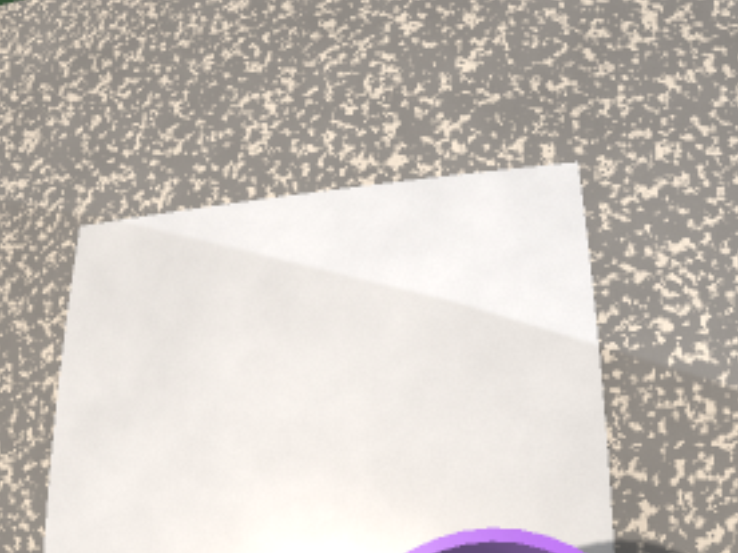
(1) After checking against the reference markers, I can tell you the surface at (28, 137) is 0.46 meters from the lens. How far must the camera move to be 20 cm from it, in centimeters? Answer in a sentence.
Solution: Going by the figure you gave, it's 26 cm.
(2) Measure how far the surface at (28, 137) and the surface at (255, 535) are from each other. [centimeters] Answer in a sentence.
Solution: It comes to 26.8 cm.
